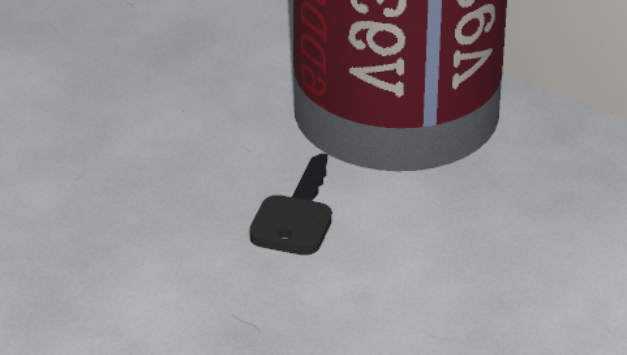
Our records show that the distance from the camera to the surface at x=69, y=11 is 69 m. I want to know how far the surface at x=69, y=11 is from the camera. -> 69 m can't be right. It looks like about 69 cm.
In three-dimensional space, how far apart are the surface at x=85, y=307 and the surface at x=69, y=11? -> 14 cm
